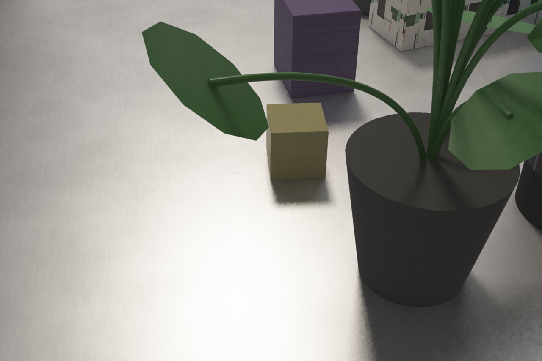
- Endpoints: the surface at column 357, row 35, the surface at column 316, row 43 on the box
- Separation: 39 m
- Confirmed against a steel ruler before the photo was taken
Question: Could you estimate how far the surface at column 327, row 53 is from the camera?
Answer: 622 mm

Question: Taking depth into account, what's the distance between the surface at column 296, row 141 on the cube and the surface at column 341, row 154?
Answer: 65 mm

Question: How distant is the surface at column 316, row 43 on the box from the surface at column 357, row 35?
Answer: 39 m can't be right. It looks like about 39 mm.

